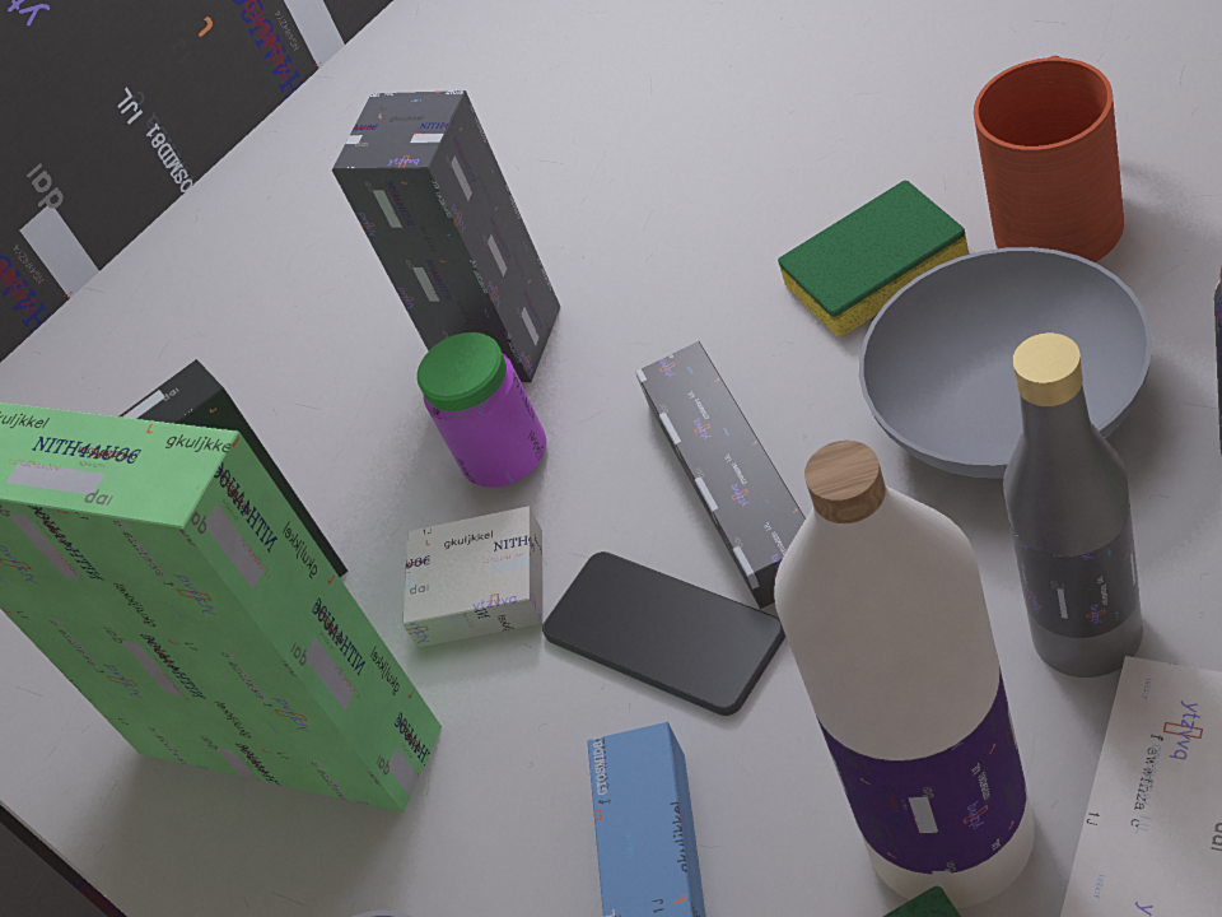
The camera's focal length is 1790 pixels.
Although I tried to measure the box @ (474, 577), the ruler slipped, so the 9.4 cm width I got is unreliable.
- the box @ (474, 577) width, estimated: 8.6 cm
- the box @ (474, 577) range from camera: 110.3 cm
